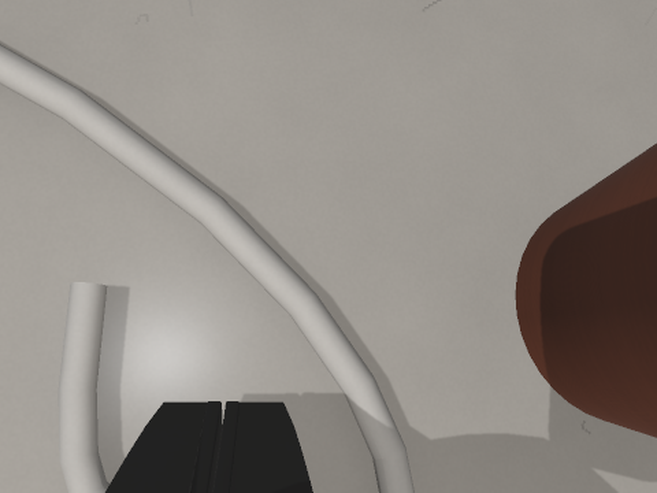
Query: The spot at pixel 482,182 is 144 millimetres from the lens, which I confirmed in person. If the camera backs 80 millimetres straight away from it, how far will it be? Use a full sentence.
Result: That would be 224 millimetres.
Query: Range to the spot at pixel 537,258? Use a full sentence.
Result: Along the camera's viewing axis, the spot at pixel 537,258 is 133 millimetres out.
